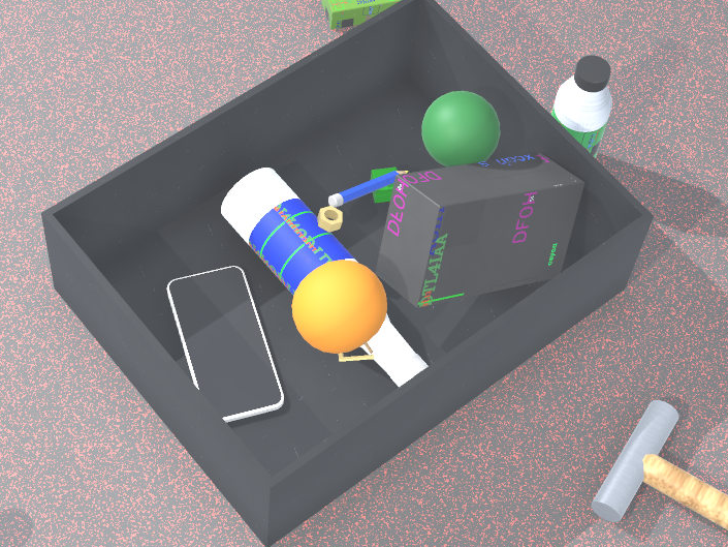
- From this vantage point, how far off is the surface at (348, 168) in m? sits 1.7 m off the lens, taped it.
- 1.7 m
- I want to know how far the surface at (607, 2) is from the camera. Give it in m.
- 1.84 m
